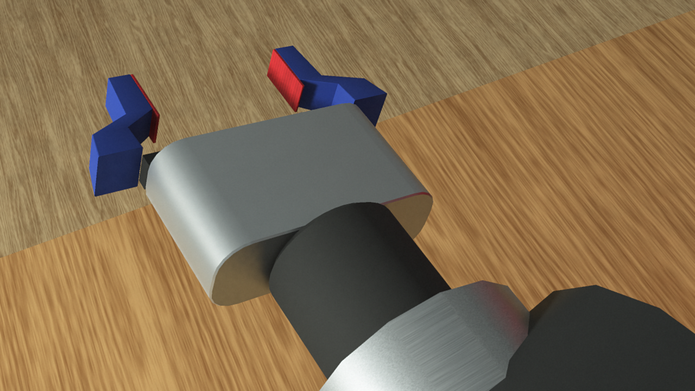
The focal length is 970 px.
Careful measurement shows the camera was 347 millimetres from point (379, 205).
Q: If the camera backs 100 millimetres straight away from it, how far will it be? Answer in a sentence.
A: That comes to 447 millimetres.
